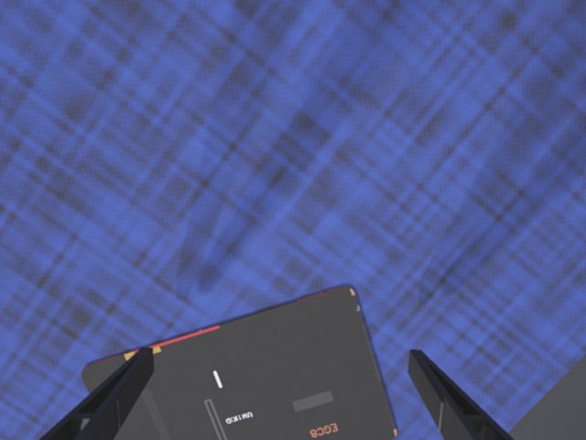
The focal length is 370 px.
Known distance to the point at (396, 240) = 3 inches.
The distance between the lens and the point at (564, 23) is 3 inches.
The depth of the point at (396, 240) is 3 inches.
